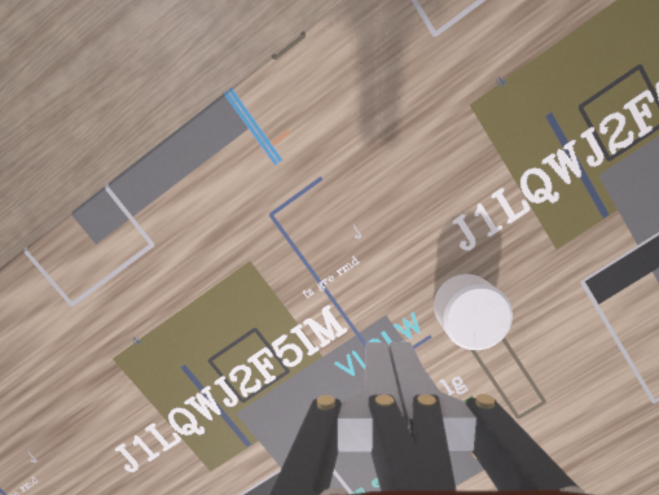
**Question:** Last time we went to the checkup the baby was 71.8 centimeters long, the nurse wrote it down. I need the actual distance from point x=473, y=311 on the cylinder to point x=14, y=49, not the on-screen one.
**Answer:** About 93.6 centimeters.

